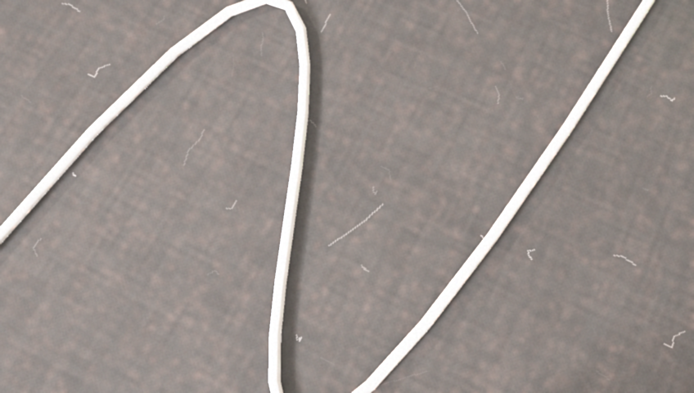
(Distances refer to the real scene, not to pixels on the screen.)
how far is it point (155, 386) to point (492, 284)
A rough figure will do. ~13 cm
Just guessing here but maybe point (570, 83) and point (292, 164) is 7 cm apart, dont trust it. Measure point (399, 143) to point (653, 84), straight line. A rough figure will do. ~11 cm
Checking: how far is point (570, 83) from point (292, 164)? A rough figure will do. ~12 cm
